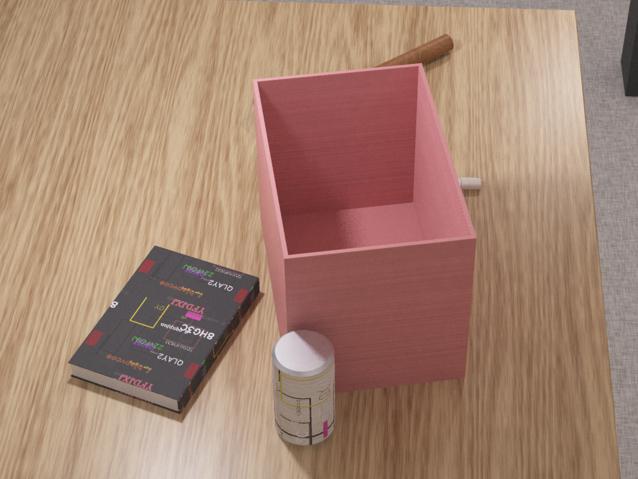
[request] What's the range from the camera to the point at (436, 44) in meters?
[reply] 2.09 m
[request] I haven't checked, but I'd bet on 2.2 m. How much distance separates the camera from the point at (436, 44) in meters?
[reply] 2.09 m
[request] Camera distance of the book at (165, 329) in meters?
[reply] 1.7 m
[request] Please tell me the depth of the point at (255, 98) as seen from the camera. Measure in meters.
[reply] 1.7 m
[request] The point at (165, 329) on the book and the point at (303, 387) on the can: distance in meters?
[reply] 0.24 m
